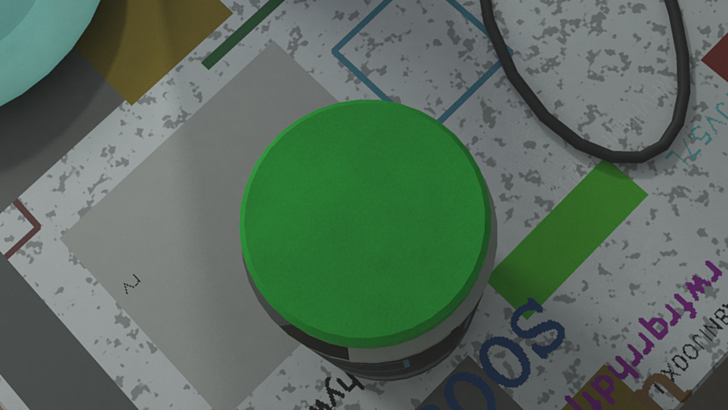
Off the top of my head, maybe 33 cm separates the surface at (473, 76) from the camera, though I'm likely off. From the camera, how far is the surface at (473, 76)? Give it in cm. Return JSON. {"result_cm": 42.5}
